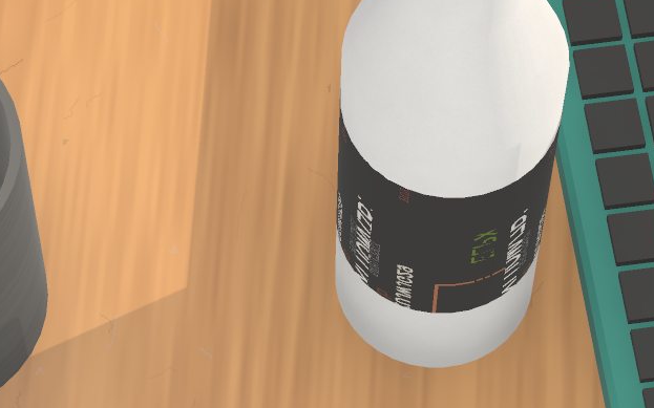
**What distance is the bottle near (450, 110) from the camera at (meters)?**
about 0.779 meters

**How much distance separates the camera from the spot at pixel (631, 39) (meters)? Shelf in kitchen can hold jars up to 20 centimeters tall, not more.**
about 0.948 meters

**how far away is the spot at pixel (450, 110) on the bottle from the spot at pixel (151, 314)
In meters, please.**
about 0.175 meters

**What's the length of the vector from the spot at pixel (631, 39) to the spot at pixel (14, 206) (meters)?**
about 0.219 meters

